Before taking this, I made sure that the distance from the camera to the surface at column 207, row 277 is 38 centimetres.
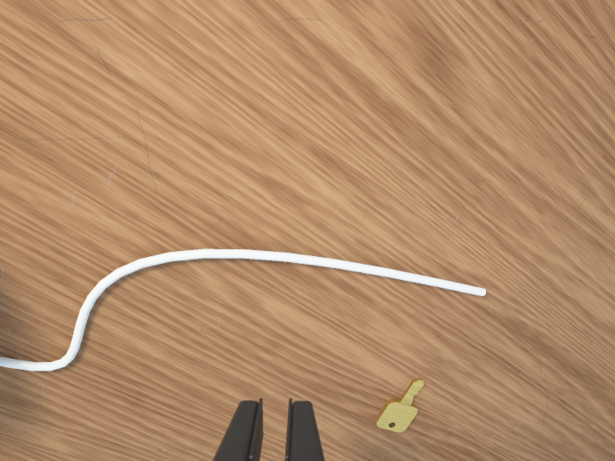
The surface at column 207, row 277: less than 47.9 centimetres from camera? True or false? true
